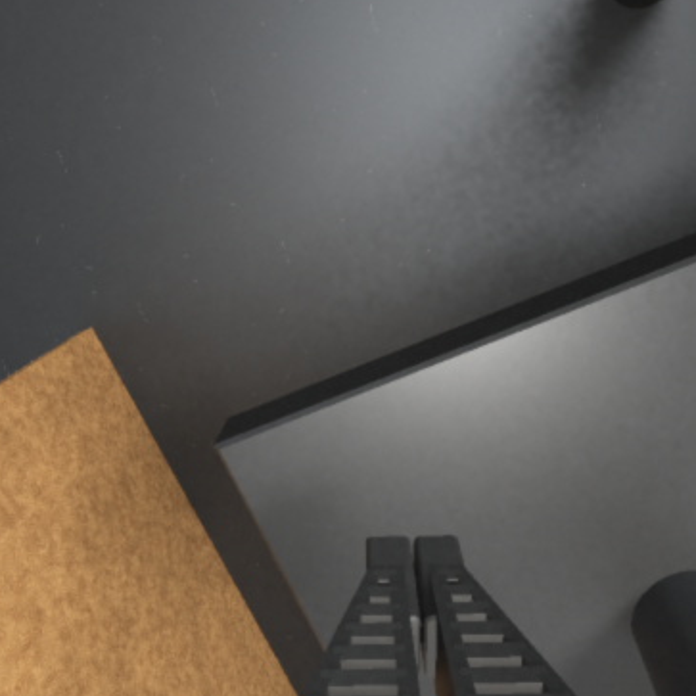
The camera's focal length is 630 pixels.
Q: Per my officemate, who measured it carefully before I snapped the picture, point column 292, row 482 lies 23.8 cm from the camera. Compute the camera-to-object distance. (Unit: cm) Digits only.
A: 23.8
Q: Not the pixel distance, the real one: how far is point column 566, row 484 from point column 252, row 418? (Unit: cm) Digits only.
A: 12.2
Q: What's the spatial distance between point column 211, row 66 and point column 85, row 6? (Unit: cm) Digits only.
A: 15.8
